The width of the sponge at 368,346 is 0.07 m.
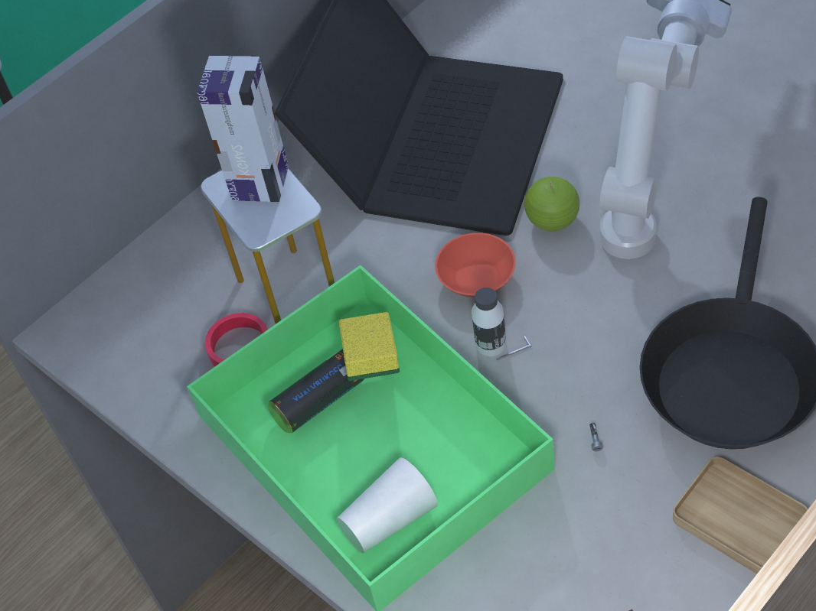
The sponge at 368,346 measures 0.07 m across.
